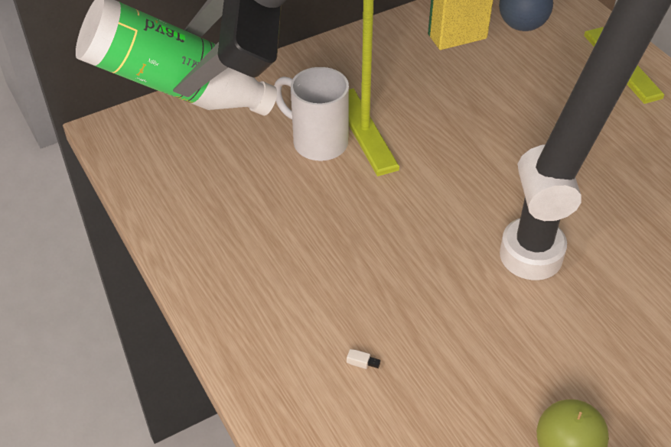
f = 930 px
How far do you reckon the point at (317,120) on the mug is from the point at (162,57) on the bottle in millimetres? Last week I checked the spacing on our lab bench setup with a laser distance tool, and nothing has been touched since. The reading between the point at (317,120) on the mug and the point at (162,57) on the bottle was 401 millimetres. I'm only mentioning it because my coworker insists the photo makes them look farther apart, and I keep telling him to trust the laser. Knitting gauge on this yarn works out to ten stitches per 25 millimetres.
401 millimetres.
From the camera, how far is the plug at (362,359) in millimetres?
1091 millimetres.
